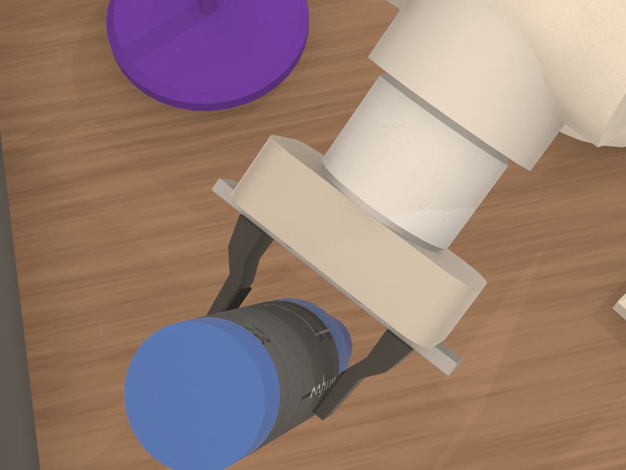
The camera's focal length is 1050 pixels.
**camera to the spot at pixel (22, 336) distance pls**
0.54 metres

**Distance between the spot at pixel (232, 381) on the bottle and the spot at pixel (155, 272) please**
0.22 metres

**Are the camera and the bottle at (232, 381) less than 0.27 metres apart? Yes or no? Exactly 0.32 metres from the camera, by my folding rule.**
no

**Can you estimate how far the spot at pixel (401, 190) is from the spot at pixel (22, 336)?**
0.23 metres

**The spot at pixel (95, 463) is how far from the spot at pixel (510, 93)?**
0.26 metres

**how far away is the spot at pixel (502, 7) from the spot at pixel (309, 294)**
0.22 metres

